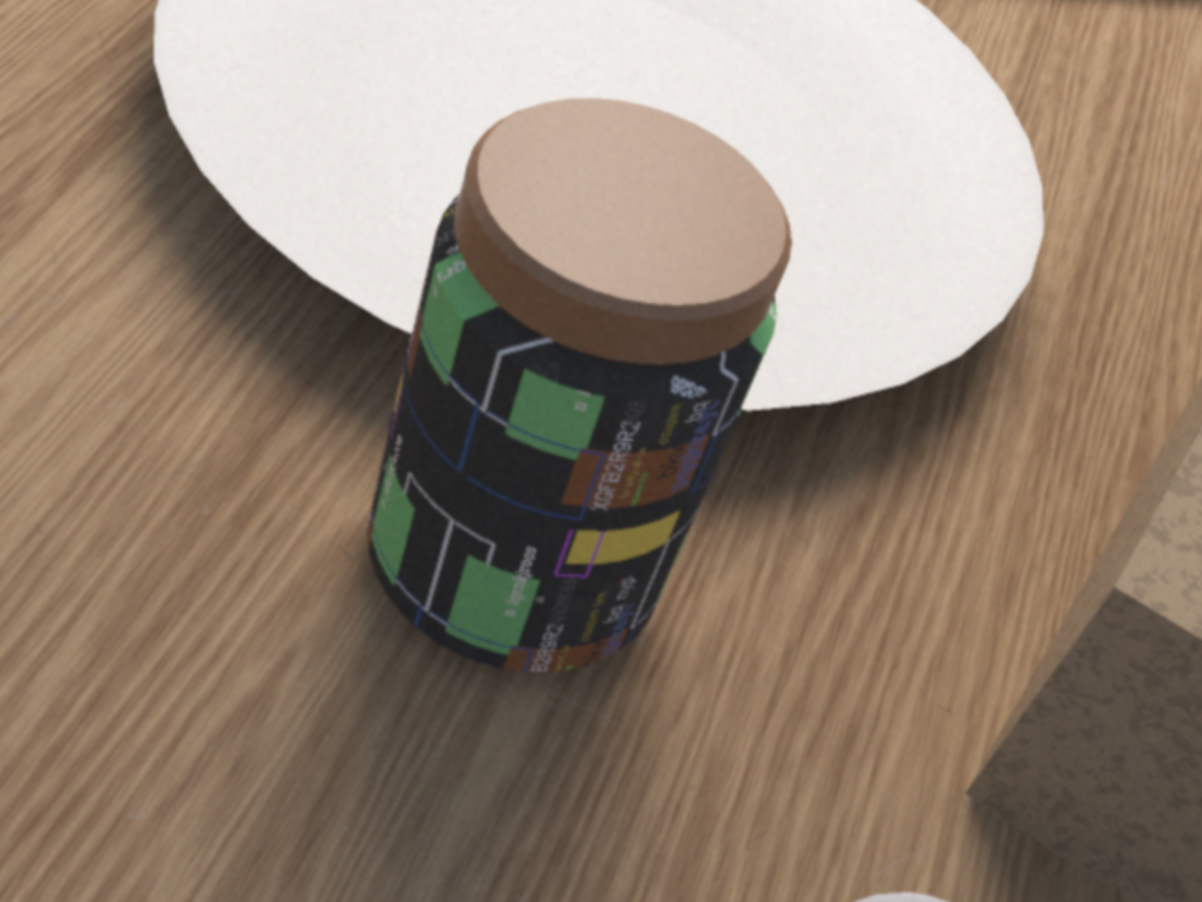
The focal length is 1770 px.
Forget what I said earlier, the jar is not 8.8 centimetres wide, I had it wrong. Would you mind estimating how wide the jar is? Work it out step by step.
Distance ≈ 34.7 cm
Edge pixels: (415, 318), (720, 451)
Apparent size = √((720 − 415)² + (451 − 318)²) = 333 px
Actual size = distance × apparent size ÷ focal length = 34.7 × 333 ÷ 1770 = 6.5 cm
